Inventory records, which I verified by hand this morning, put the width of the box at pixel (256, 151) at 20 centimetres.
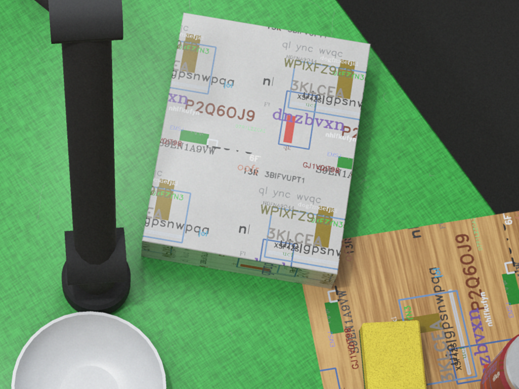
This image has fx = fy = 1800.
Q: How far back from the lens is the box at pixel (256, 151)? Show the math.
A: True size = 20.0 cm, as given
Edges: (162, 134), (352, 166)
Size in pixels = sqrt((352 - 162)**2 + (166 - 134)**2) = 193 px
Depth = focal length * true size / size in pixels = 1800 * 20.0 / 193 = 186.5 cm
